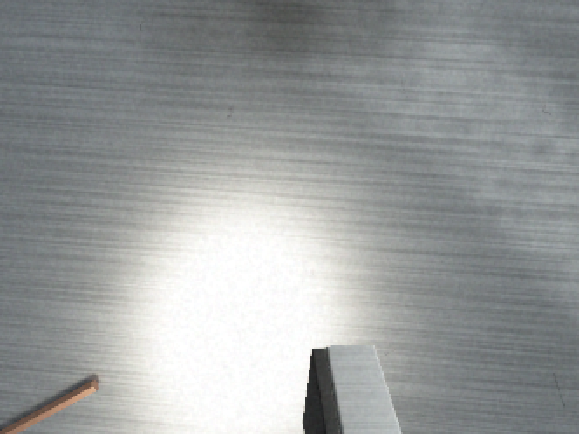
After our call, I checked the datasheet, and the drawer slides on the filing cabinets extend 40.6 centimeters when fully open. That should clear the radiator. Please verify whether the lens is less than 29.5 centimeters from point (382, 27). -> Yes
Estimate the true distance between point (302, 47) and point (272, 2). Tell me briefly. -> The distance from point (302, 47) to point (272, 2) is 1.5 centimeters.
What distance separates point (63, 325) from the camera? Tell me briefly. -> The distance between the lens and point (63, 325) is 23.7 centimeters.
